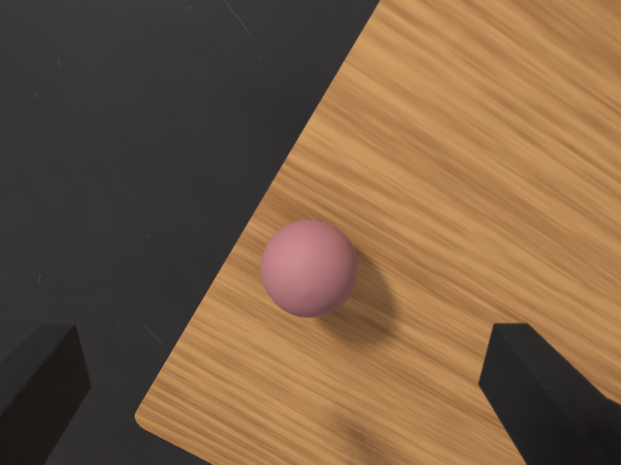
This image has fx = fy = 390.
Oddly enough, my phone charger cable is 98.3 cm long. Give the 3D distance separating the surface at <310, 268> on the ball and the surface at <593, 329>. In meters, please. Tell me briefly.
0.15 metres or so.
